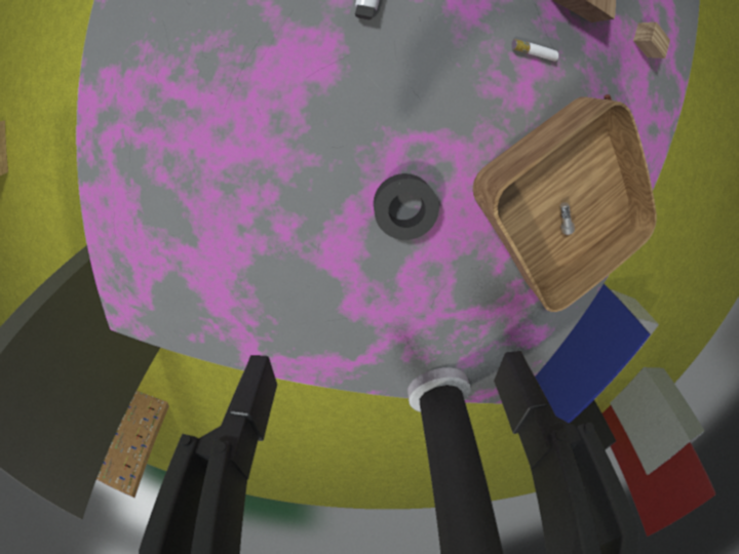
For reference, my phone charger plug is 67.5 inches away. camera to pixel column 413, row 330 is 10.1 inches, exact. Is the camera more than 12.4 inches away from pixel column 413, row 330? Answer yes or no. No.
